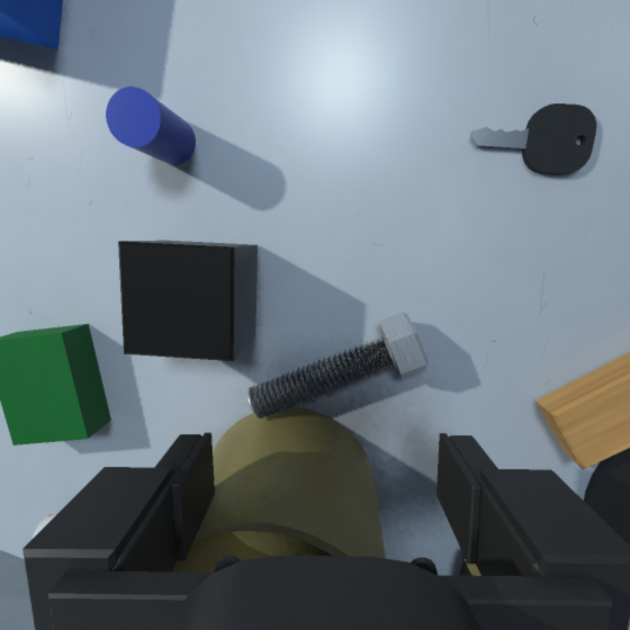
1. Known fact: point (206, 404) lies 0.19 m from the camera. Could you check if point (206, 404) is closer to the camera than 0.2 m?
Yes.
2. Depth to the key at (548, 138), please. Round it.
The depth is 0.16 m.
